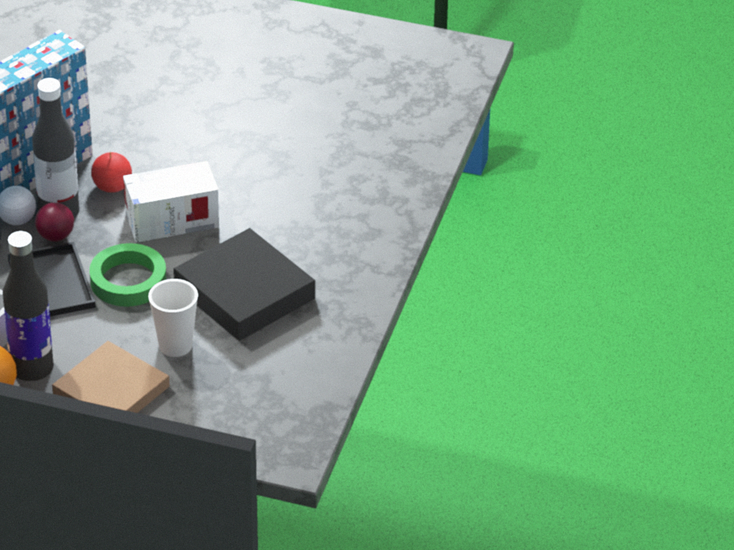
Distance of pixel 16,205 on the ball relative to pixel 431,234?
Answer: I get 2 feet.
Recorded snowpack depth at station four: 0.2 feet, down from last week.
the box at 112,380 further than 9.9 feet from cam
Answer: yes
